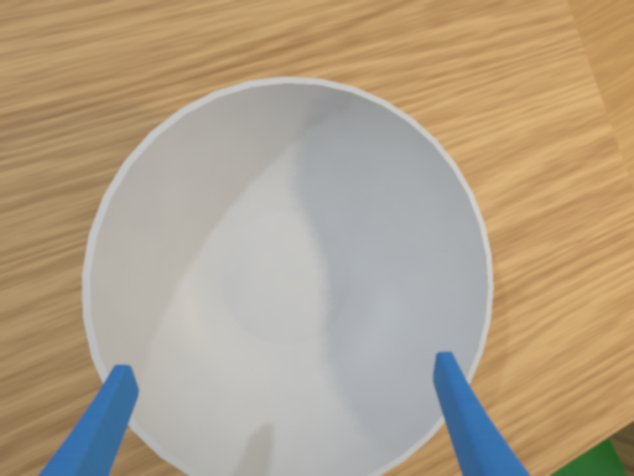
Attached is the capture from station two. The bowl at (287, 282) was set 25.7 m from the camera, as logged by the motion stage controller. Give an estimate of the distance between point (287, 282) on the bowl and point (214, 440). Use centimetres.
Approximately 9.2 cm.
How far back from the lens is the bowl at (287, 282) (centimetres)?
That 25.7 m doesn't fit this picture. I'd estimate 25.7 cm.
